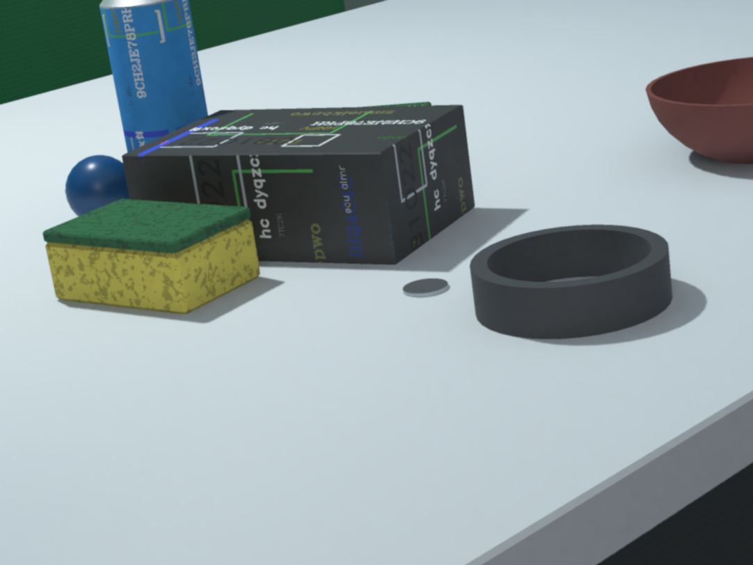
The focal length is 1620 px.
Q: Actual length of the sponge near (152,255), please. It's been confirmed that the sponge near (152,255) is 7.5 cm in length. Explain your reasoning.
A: Physical size = 7.5 cm (from the question)
So the length is 7.5 cm.
